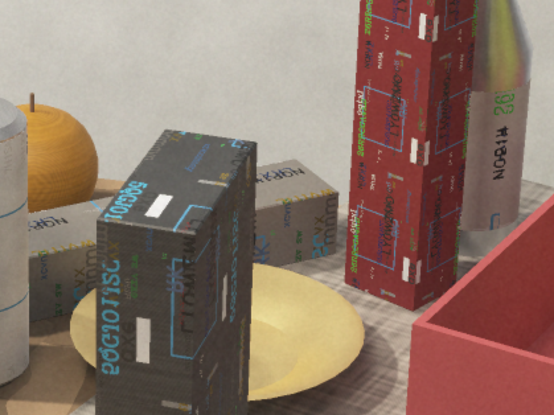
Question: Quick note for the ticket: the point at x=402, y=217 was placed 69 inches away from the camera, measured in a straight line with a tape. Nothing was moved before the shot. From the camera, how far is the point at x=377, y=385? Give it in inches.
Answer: About 66.2 inches.

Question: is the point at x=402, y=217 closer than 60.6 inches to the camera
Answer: Nope.

